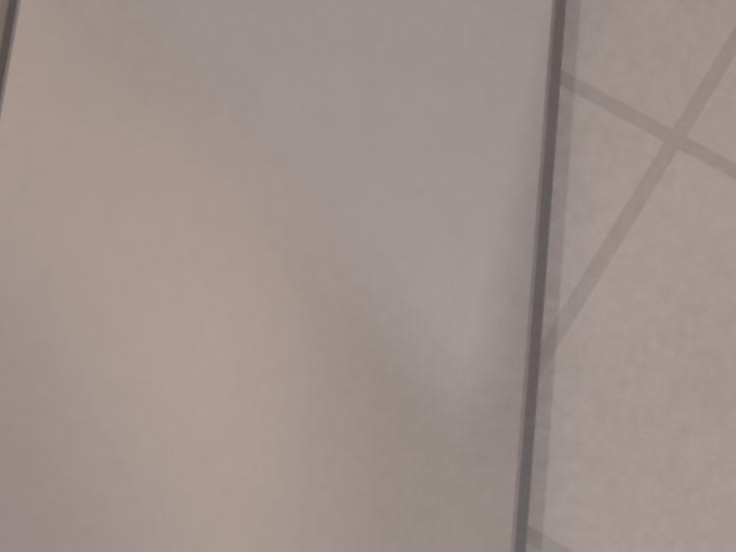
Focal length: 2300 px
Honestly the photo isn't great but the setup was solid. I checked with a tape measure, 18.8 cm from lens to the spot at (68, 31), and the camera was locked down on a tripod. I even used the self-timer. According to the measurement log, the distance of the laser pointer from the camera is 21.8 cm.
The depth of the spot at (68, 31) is 18.8 cm.
